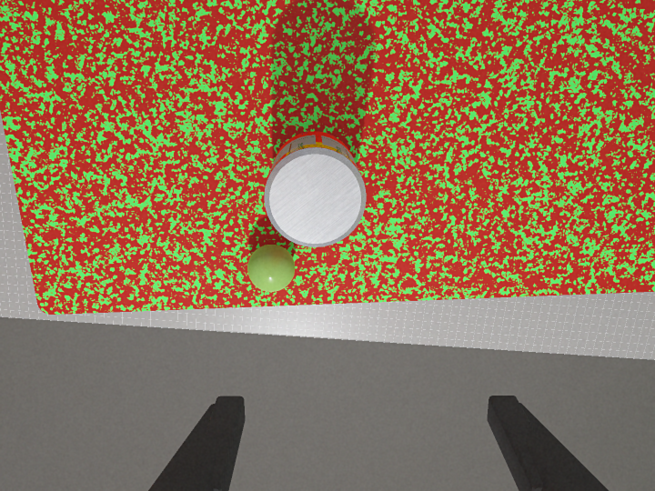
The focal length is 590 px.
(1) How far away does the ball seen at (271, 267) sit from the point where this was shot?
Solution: The camera is separated from the ball seen at (271, 267) by 20 inches.
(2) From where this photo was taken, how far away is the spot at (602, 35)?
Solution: The camera sees the spot at (602, 35) at a depth of 19.6 inches.
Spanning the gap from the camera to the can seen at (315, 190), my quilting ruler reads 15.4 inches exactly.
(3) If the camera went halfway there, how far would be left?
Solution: Going by the figure you gave, it's 7.7 inches.
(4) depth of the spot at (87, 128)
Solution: Seen from the camera, the spot at (87, 128) lies at a depth of 18.7 inches.
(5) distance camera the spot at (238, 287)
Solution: Relative to the camera, the spot at (238, 287) sits at a depth of 20.5 inches.
